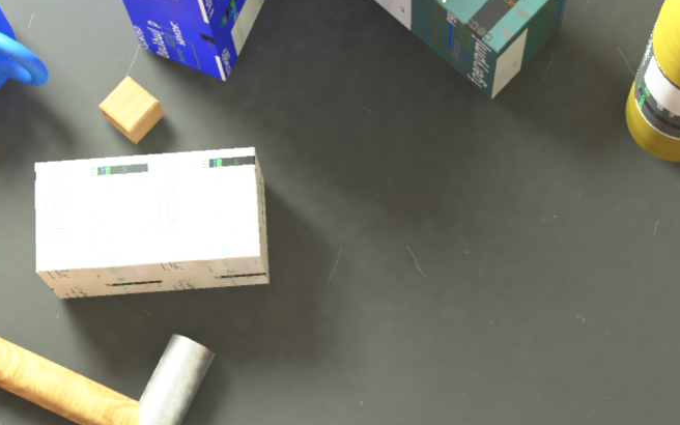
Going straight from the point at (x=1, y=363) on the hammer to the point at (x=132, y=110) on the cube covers 16.4 cm.
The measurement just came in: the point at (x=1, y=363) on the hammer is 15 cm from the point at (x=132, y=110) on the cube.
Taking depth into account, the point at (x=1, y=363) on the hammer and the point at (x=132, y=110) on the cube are 15 cm apart.
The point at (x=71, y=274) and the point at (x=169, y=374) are 7.2 cm apart.
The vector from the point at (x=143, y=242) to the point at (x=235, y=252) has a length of 4.7 cm.
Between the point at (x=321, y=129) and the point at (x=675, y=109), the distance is 19.6 cm.
